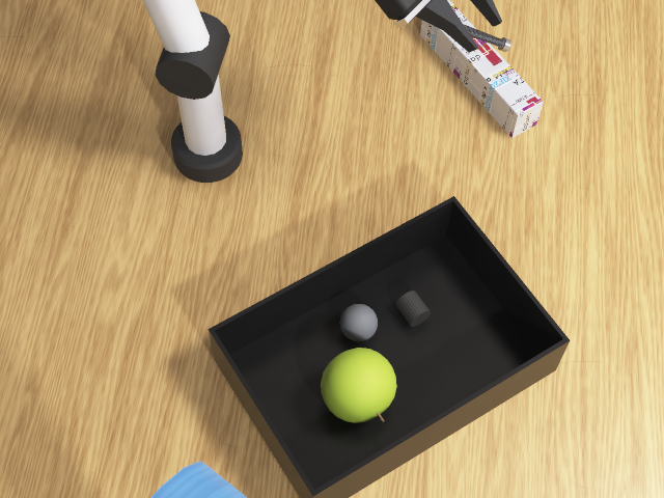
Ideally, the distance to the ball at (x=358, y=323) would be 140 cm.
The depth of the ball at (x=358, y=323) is 112.3 cm.
